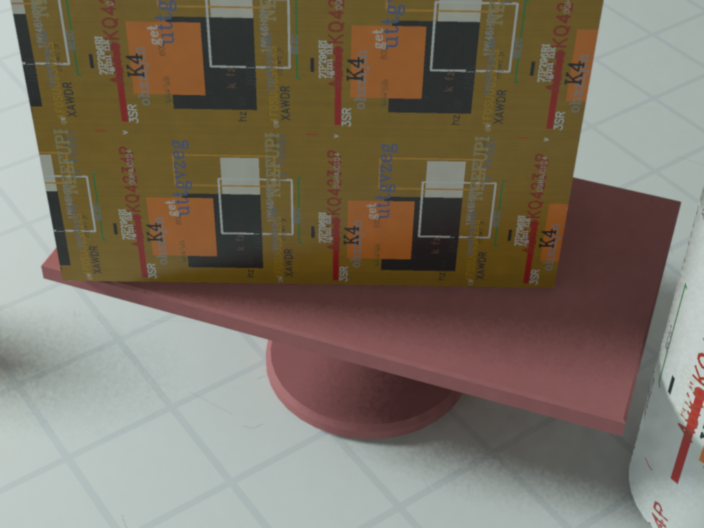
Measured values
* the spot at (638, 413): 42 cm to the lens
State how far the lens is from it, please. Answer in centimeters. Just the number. 42
